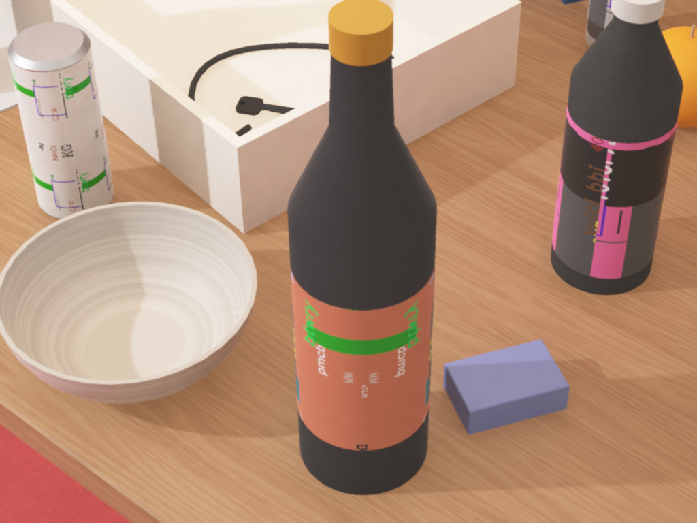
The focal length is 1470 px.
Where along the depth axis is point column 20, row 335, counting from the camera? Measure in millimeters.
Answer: 903 millimeters
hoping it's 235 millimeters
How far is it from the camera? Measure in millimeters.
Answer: 903 millimeters
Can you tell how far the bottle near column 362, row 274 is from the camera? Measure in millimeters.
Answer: 727 millimeters
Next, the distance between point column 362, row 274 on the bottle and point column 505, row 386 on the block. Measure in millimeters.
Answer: 187 millimeters
